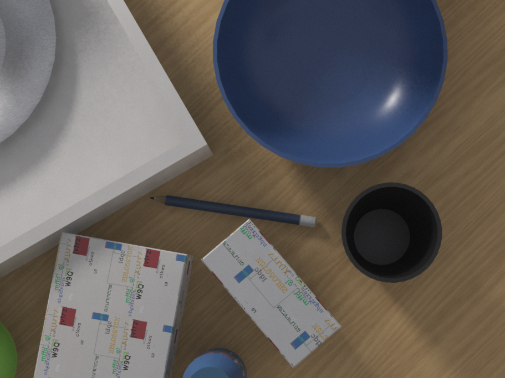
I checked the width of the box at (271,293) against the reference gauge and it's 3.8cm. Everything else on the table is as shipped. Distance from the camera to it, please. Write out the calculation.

Real size ≈ 3.8 cm (given)
Endpoints: (247, 313), (295, 273)
Size in pixels = √((295 − 247)² + (313 − 273)²) = 62 px
Focal length ≈ 1230 px
Depth = focal length × real size / size in pixels = 1230 × 3.8 / 62 = 75.4 cm
